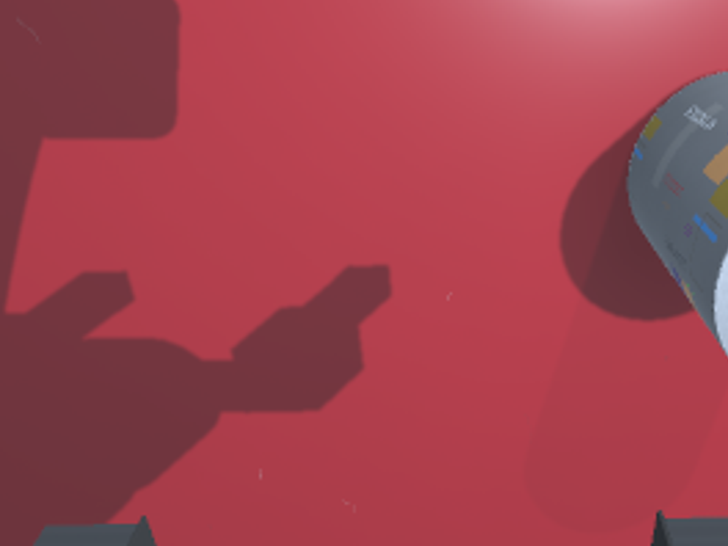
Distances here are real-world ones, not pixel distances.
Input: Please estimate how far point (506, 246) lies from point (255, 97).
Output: Approximately 11 centimeters.
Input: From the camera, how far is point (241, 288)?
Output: Approximately 31.9 centimeters.
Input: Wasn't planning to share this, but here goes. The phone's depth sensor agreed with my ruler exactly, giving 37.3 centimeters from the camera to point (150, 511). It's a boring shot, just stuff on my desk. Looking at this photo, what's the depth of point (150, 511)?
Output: 37.3 centimeters.
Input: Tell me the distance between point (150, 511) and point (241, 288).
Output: Approximately 13.6 centimeters.
